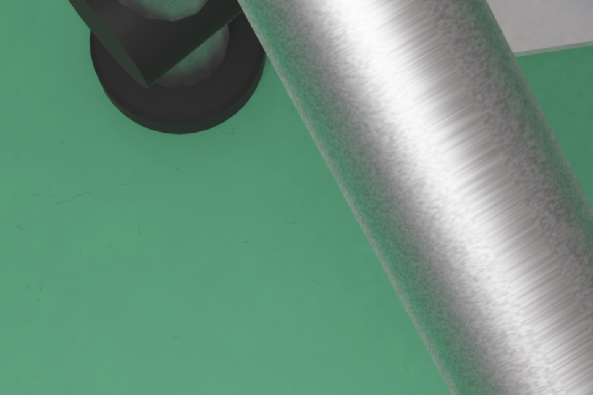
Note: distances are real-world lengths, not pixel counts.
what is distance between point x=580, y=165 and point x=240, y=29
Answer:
9.9 inches
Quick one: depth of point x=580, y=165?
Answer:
44.9 inches
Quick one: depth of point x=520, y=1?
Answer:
45.3 inches
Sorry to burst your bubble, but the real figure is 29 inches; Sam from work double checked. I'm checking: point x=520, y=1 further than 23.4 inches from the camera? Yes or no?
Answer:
yes
